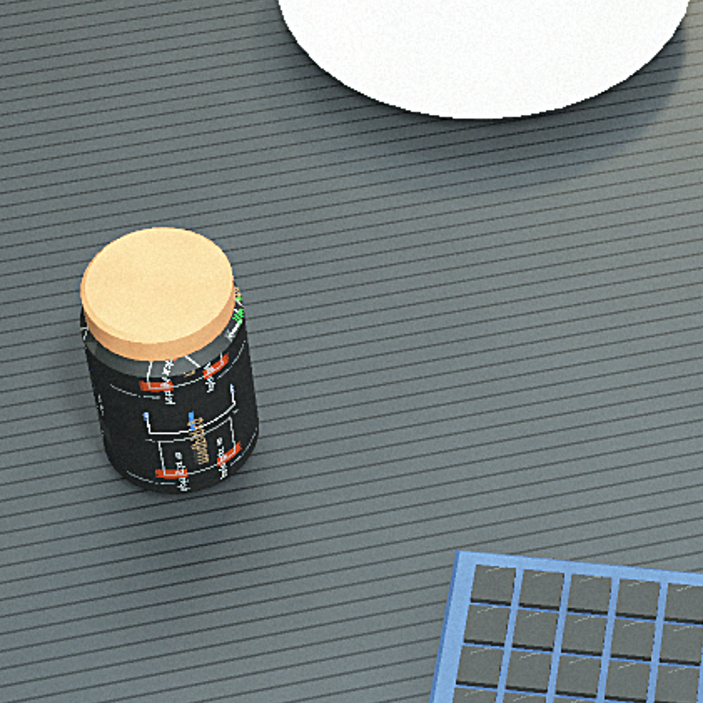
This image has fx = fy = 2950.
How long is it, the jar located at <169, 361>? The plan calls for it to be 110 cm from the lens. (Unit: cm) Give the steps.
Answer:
Depth ~ 117.7 cm
Endpoints: (144, 231), (196, 490)
Span in the image = sqrt((196 - 144)**2 + (490 - 231)**2) = 264 px
True span = depth * span in the image / focal length = 117.7 * 264 / 2950 = 10.5 cm
